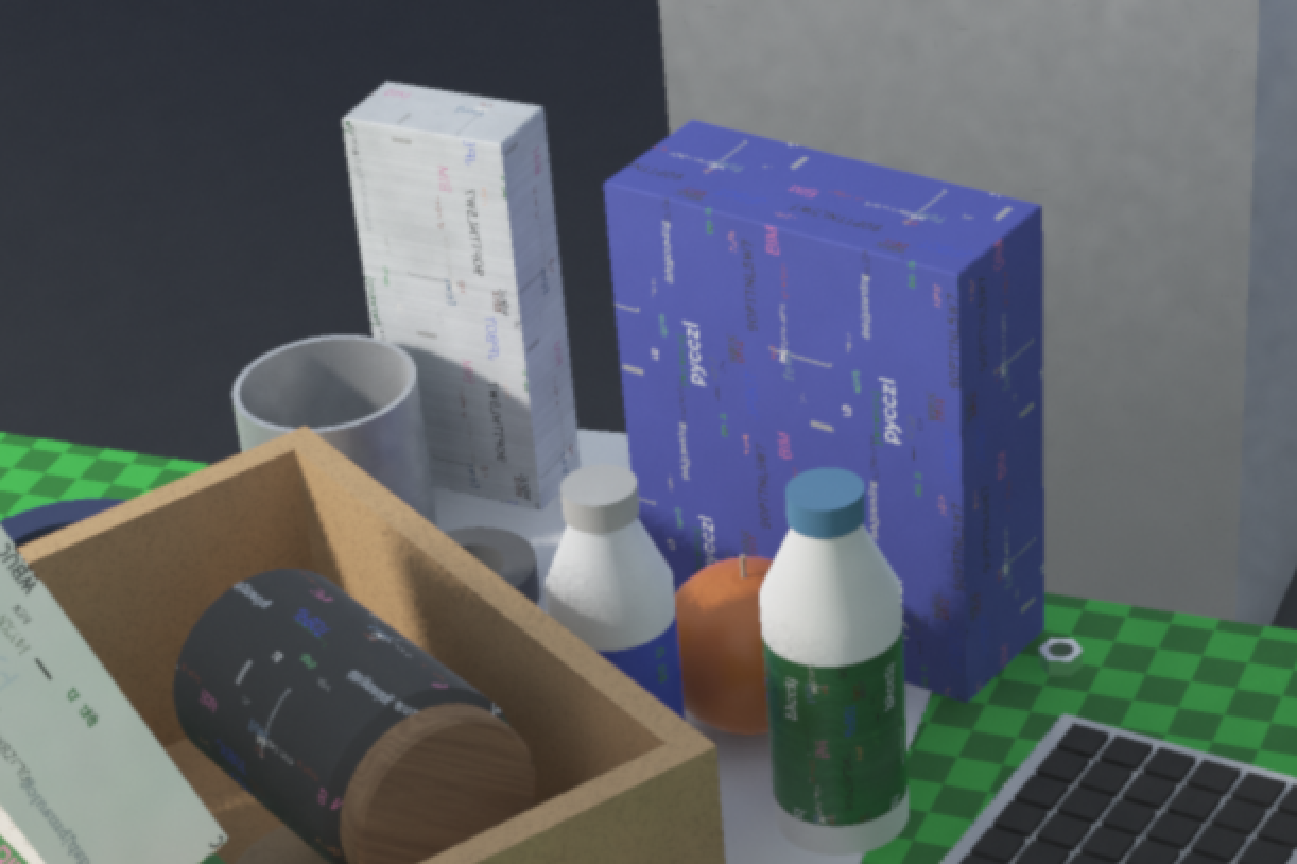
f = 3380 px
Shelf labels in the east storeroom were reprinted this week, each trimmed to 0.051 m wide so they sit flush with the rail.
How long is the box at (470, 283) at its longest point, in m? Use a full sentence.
The span of the box at (470, 283) along its longest direction is 0.2 m.
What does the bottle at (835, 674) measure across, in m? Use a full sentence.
In reality, the bottle at (835, 674) is 0.05 m wide.
